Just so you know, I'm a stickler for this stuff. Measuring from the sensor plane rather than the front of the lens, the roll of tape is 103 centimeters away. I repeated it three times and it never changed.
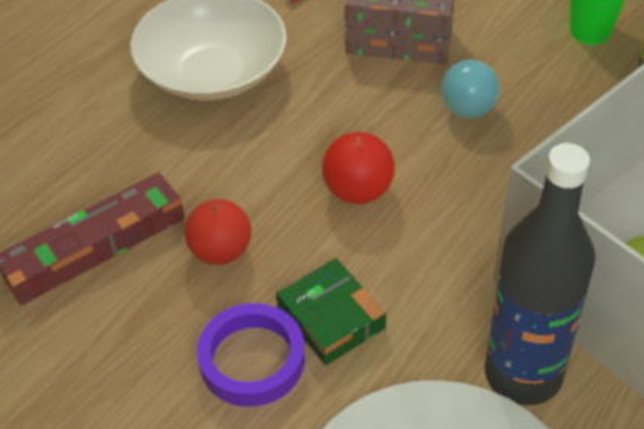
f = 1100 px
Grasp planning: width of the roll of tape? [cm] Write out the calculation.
Distance from the camera = 103.0 cm (from the question)
Opposite edges: (200, 363), (303, 346)
Apparent size = √((303 − 200)² + (363 − 346)²) = 104 px
True size = distance from the camera × apparent size / focal length = 103.0 × 104 / 1100 = 9.7 cm
